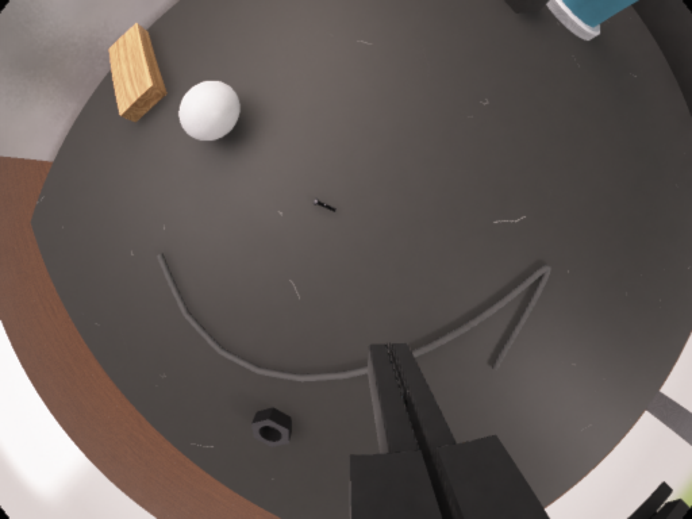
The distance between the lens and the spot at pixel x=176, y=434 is 209 mm.
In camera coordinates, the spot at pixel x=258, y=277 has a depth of 182 mm.
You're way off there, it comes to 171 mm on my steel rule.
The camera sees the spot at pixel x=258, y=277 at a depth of 171 mm.
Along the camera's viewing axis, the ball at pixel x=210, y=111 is 120 mm out.
